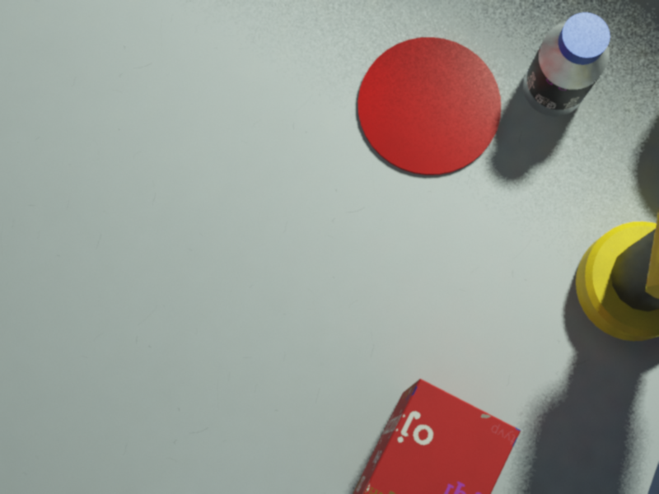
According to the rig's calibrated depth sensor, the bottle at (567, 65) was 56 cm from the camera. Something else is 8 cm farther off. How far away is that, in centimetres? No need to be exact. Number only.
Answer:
64
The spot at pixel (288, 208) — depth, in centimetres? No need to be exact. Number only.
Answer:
61
